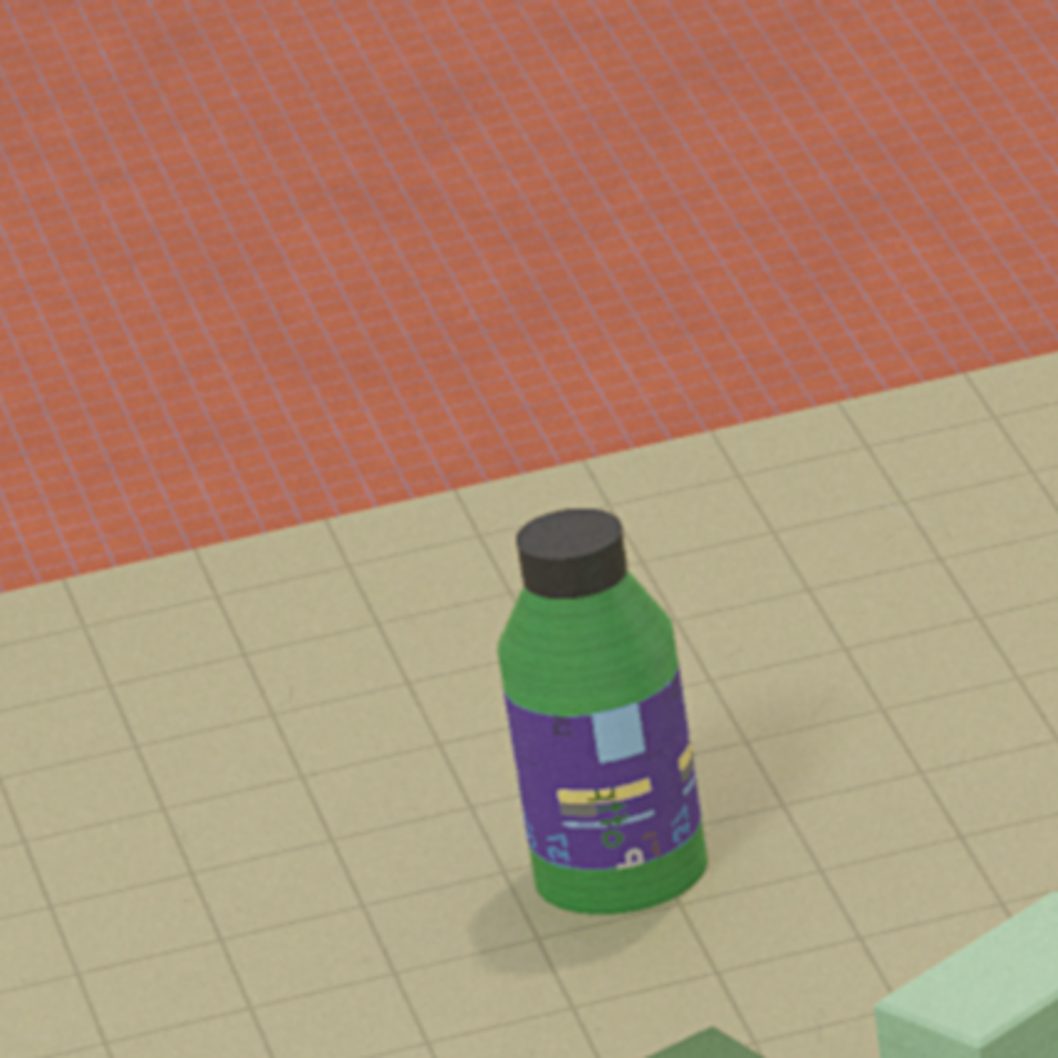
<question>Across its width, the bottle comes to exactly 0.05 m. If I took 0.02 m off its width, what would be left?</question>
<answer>0.03 m</answer>
